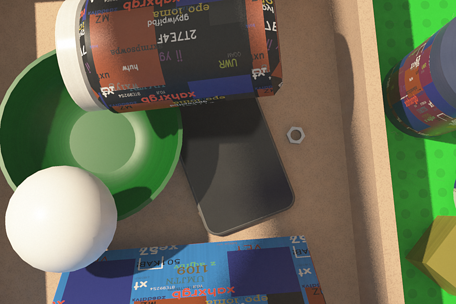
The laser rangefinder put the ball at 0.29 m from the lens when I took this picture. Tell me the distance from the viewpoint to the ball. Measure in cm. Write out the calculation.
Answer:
Depth ≈ 29.0 cm (as stated)
No estimate is needed, so the answer is 29.0 cm.
